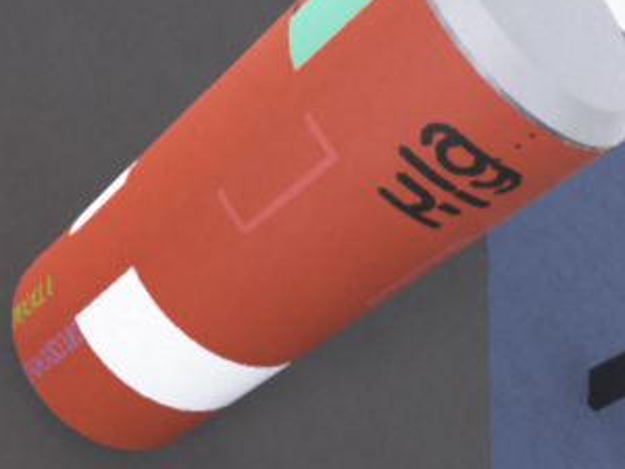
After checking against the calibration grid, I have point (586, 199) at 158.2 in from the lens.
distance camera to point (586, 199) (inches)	158.2
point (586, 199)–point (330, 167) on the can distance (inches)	155.7
